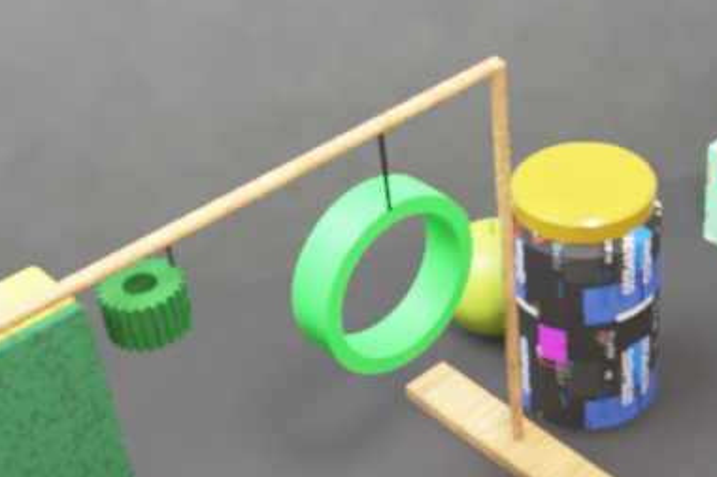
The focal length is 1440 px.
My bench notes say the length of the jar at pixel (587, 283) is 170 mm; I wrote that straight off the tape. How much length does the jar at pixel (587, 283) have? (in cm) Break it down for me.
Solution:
Actual span ≈ 17.0 cm (from the question)
So the length is 17.0 cm.
